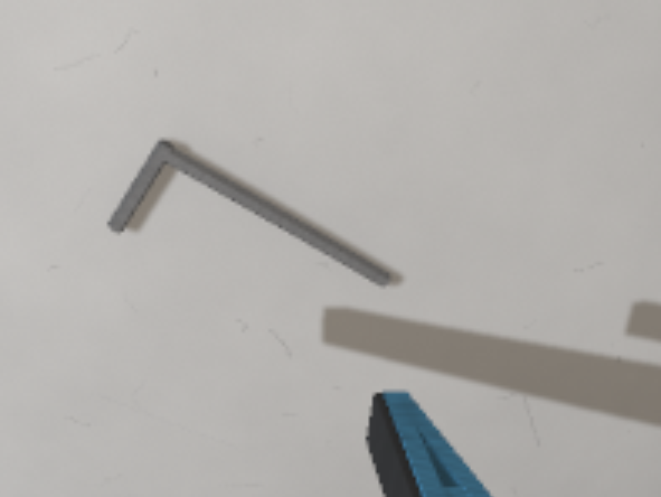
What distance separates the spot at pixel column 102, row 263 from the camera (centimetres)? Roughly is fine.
20

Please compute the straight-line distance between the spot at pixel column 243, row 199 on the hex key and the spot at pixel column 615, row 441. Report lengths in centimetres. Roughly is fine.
17

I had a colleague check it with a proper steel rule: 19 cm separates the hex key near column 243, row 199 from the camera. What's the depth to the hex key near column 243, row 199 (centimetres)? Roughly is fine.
19

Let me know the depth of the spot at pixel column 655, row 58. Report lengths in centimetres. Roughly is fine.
19

